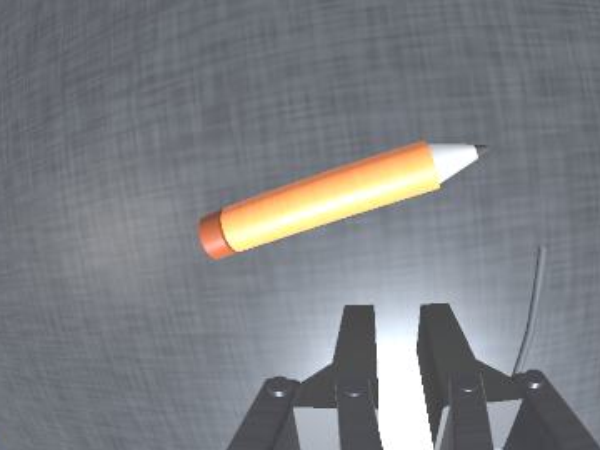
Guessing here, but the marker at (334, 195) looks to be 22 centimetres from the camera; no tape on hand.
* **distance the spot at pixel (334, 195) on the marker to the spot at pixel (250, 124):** 4 centimetres
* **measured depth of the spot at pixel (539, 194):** 10 centimetres
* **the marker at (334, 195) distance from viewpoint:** 10 centimetres
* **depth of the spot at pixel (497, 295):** 11 centimetres
